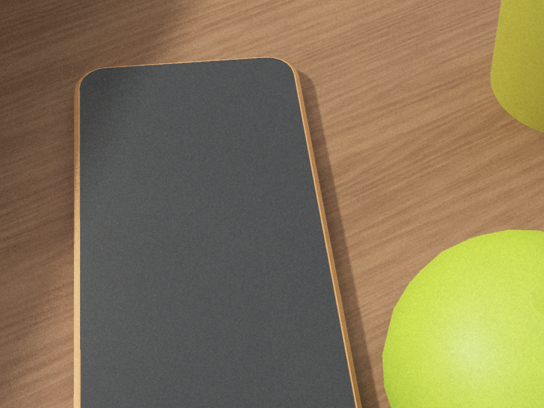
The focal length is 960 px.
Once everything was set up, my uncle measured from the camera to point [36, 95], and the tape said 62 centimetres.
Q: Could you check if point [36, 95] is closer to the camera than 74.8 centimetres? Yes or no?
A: Yes.
